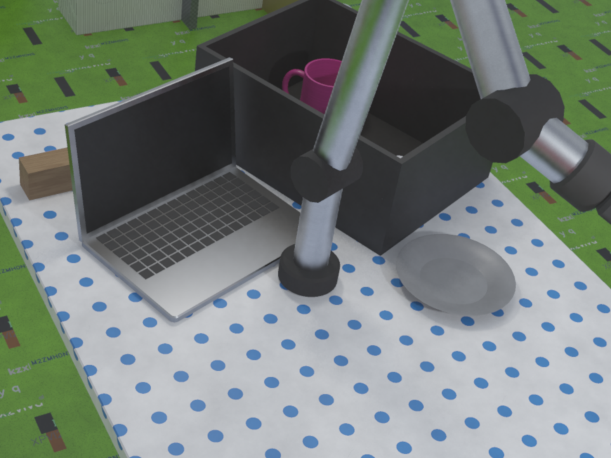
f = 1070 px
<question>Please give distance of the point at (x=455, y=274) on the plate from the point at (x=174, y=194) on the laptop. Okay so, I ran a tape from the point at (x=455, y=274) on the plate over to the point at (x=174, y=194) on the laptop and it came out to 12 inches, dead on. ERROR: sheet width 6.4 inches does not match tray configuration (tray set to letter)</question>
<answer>12 inches</answer>
